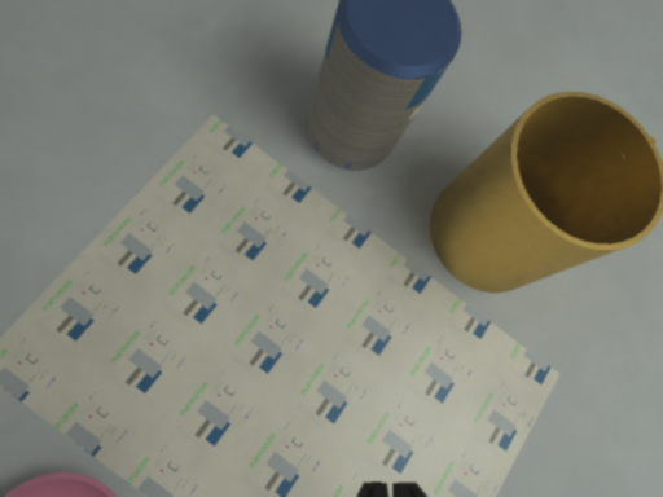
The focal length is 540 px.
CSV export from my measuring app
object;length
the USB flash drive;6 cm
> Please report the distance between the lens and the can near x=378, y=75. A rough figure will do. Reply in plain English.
I'd say 27 cm.
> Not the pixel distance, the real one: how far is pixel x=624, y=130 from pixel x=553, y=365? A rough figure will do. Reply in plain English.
I'd say 16 cm.
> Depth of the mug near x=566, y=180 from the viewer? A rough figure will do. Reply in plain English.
Estimated at 35 cm.
